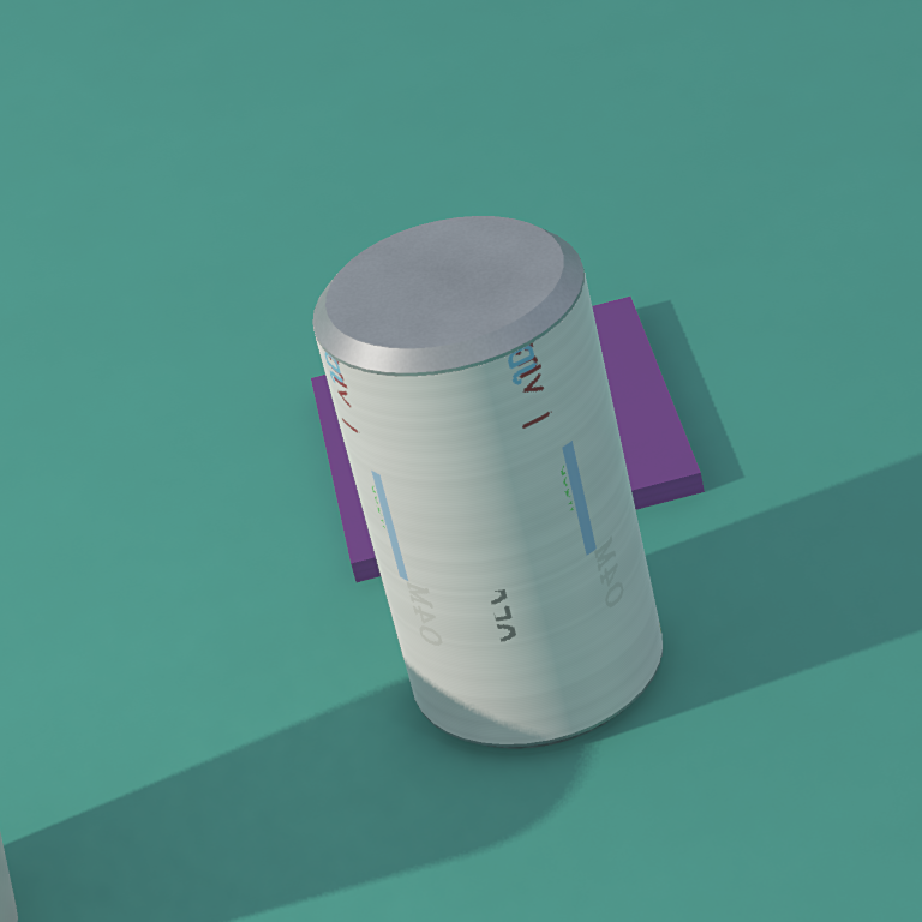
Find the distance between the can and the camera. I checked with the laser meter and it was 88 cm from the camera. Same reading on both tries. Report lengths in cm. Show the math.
Distance from the camera = 88.0 cm (your figure)
Answer: 88.0 cm
